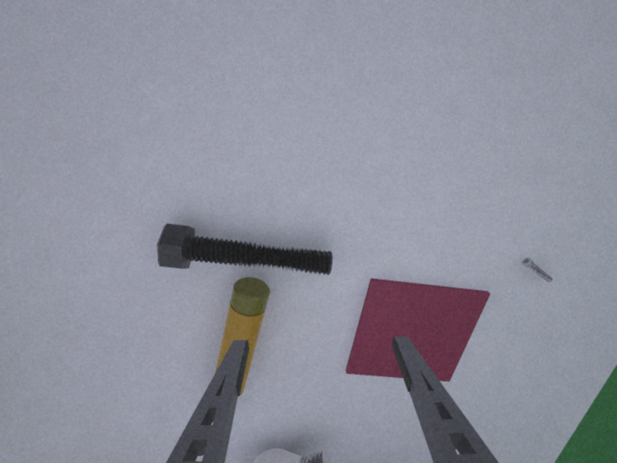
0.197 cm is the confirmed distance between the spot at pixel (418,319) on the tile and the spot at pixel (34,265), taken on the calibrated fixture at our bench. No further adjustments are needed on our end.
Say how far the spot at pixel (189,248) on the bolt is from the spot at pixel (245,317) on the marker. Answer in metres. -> 0.041 m
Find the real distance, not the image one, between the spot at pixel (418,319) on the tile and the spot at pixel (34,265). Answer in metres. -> That 0.197 cm doesn't fit this picture. I'd estimate 0.197 m.
